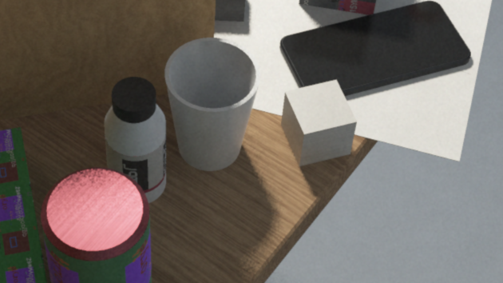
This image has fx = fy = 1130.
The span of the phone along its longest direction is 14.3 cm.
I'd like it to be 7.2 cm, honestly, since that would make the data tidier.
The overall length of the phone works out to 14.3 cm.
